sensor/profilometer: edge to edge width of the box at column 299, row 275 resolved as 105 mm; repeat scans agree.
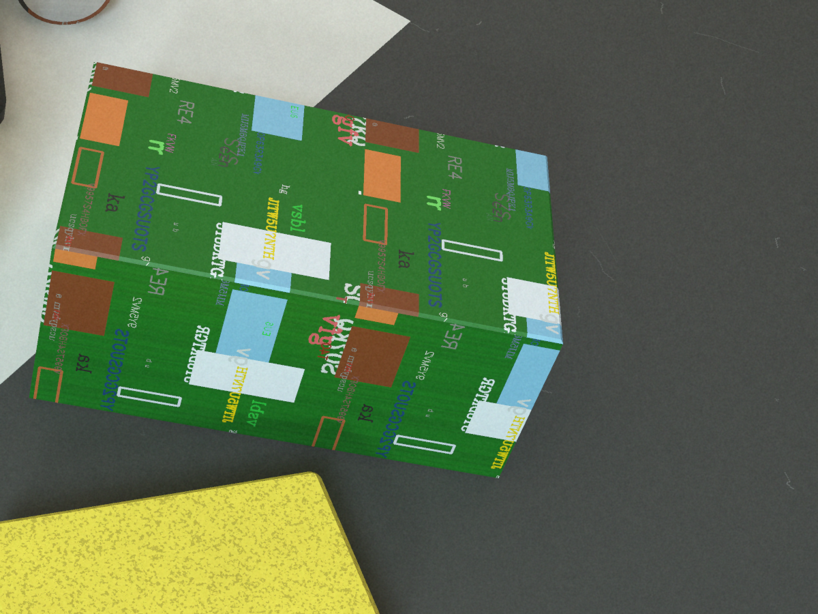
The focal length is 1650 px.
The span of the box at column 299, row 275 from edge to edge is 105 mm.
